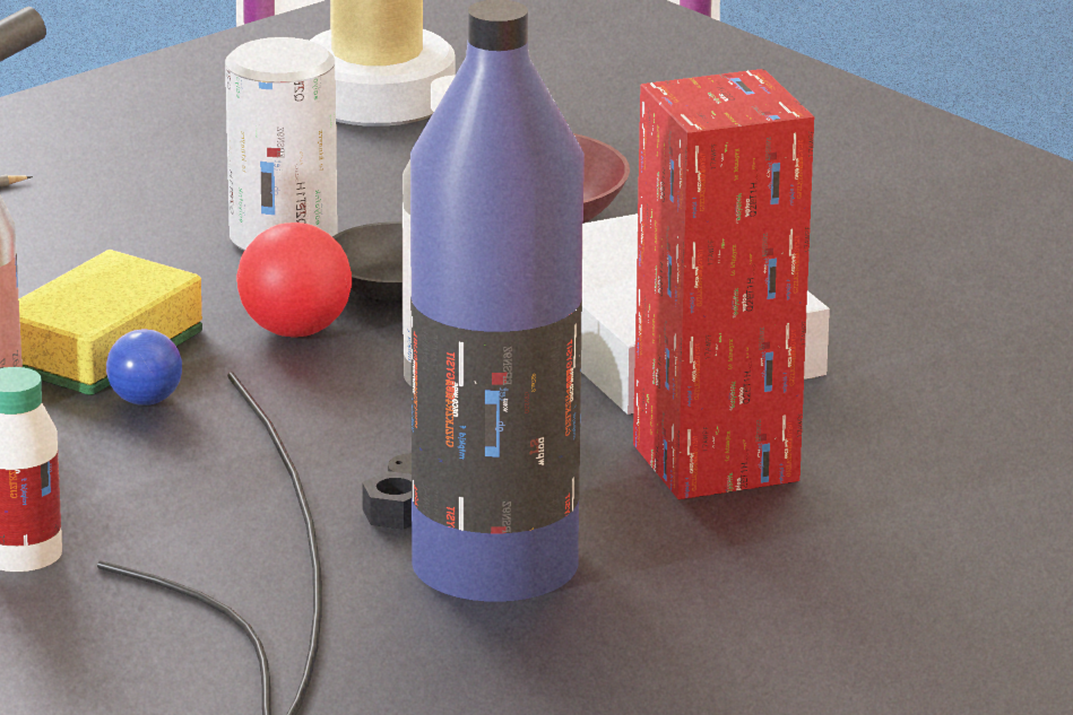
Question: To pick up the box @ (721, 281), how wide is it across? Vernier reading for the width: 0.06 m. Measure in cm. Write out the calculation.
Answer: Real span ≈ 6.0 cm (from the question)
Answer: 6.0 cm
